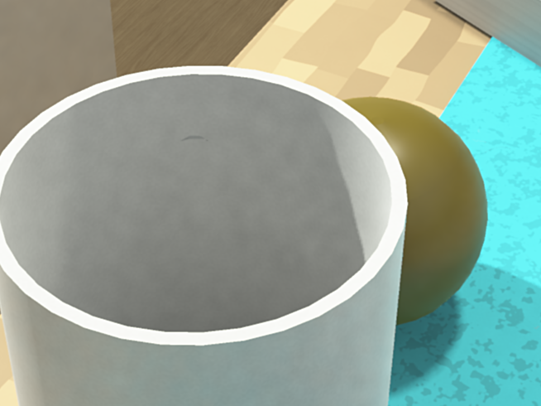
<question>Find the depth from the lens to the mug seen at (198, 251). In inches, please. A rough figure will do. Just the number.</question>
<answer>13</answer>
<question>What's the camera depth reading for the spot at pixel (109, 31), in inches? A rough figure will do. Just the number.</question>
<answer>58</answer>
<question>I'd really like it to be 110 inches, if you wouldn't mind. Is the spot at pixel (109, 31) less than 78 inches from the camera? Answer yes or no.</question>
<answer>yes</answer>
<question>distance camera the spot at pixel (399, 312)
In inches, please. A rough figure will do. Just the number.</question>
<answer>14</answer>
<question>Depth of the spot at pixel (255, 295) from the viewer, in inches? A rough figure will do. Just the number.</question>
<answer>13</answer>
